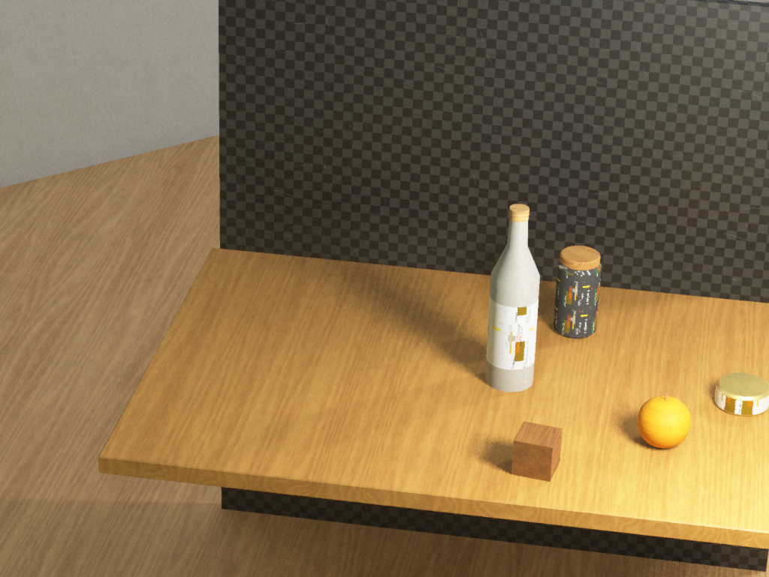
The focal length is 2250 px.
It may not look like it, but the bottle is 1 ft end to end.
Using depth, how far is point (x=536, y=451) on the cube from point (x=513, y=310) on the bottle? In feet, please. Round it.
1 ft.
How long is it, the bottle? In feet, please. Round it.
1 ft.
